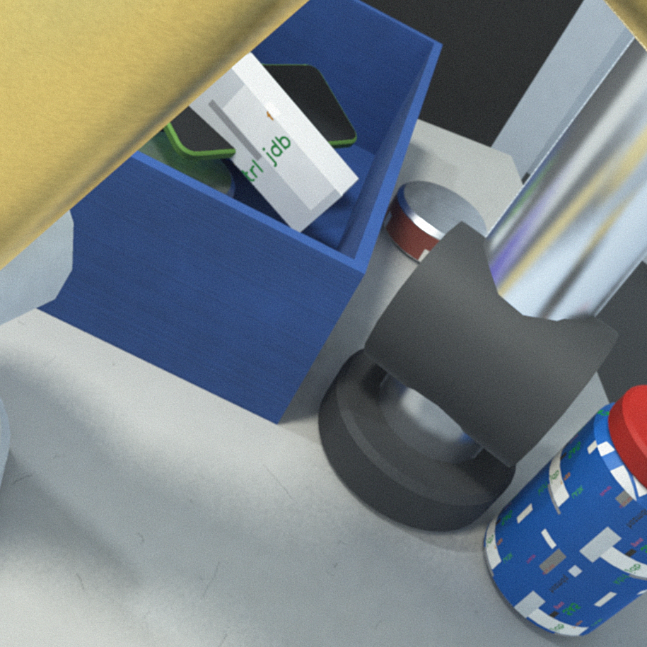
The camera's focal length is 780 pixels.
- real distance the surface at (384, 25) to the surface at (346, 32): 34 mm.
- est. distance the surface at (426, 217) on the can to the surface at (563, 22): 394 mm.
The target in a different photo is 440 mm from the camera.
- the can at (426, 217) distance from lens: 630 mm.
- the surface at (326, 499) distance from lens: 429 mm.
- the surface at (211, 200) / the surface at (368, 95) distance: 381 mm.
